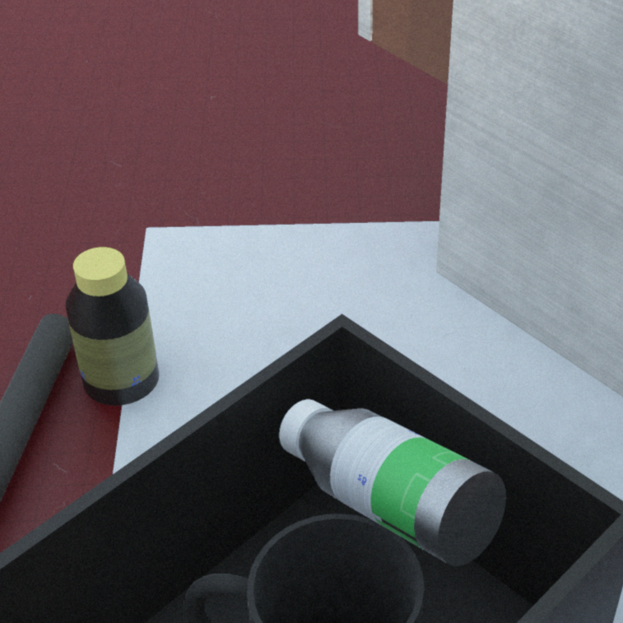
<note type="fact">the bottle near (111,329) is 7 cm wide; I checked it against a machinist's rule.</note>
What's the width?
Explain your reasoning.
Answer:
Actual span = 7.0 cm (given)
There's nothing to calculate: the width is 7.0 cm.
